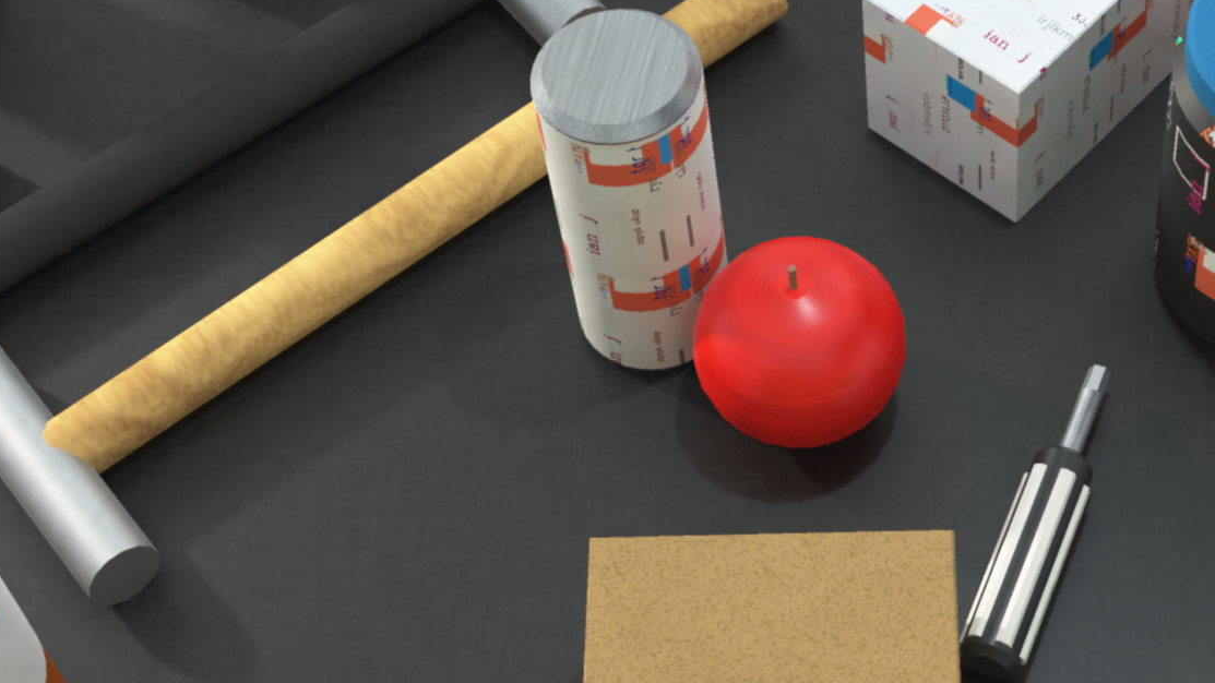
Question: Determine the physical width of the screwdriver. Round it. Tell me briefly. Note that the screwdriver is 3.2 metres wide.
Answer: It looks closer to 0.02 metres, so I'd double-check that 3.2 metres.

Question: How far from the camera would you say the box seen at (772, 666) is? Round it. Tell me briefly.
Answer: 0.77 metres, roughly.

